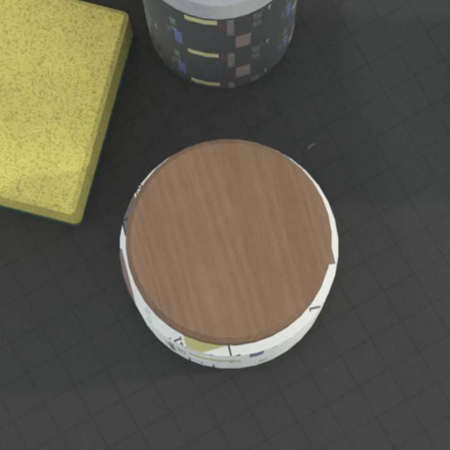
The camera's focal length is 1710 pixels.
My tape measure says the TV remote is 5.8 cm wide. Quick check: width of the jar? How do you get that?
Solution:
Distance from the camera: about 67.1 cm
Opposite edges: (137, 305), (326, 199)
Apparent span = sqrt((326 - 137)^2 + (305 - 199)^2) = 217 px
Physical span = distance from the camera * apparent span / focal length = 67.1 * 217 / 1710 = 8.5 cm
